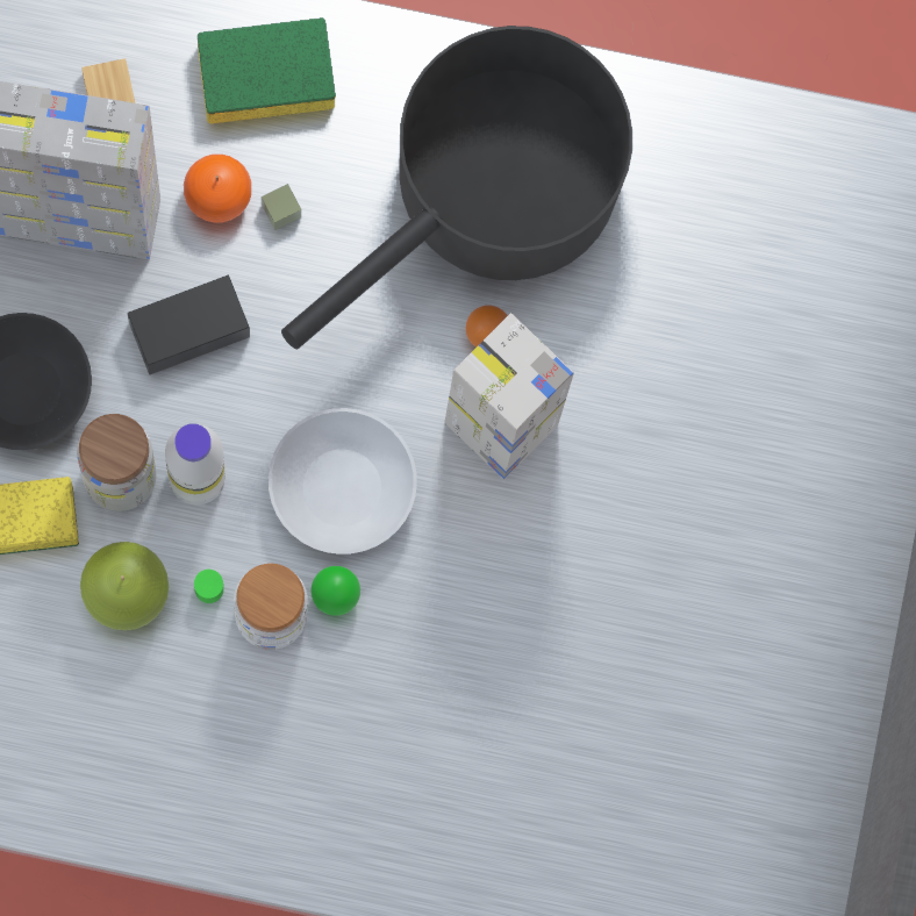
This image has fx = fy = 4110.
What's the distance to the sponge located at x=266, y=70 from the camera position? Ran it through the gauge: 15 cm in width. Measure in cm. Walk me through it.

True size ≈ 15.0 cm (your figure)
Edges: (202, 78), (330, 62)
Size in the image = √((330 - 202)² + (78 - 62)²) = 129 px
Depth = focal length × true size / size in the image = 4110 × 15.0 / 129 = 477.9 cm
